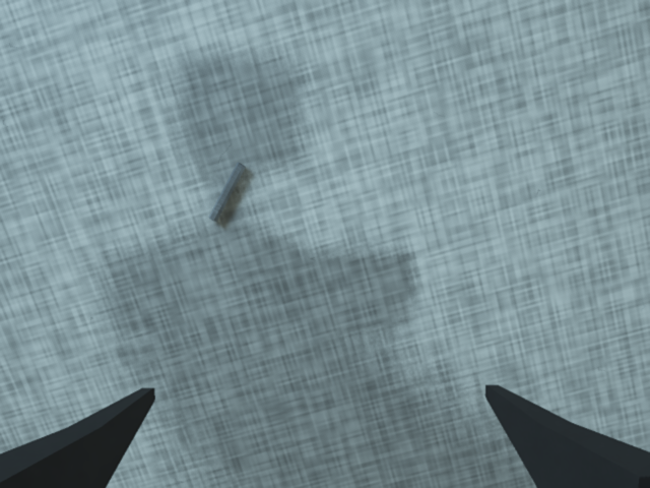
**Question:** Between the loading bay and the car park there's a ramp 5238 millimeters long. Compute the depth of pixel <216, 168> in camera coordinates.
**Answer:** 269 millimeters.

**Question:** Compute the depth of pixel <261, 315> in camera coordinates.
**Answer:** 284 millimeters.

